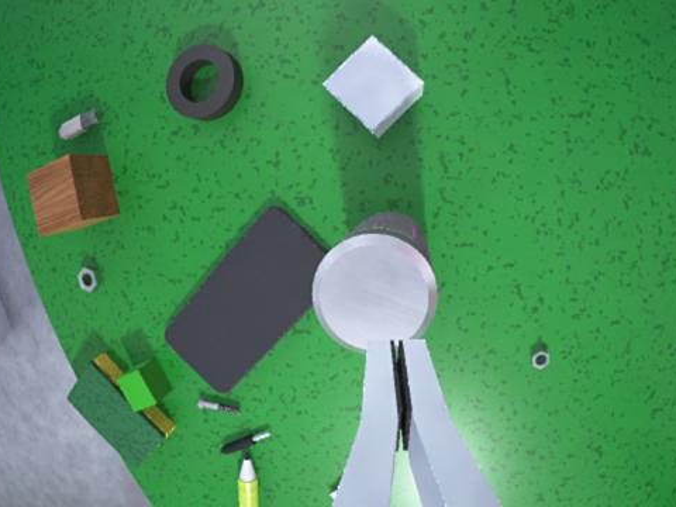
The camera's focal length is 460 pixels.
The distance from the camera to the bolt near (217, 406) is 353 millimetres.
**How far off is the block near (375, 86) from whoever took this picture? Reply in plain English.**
The camera is separated from the block near (375, 86) by 258 millimetres.

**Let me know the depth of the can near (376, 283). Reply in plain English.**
The distance from the camera to the can near (376, 283) is 185 millimetres.

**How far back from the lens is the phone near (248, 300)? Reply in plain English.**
The depth of the phone near (248, 300) is 331 millimetres.

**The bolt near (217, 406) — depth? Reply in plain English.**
The distance between the lens and the bolt near (217, 406) is 353 millimetres.

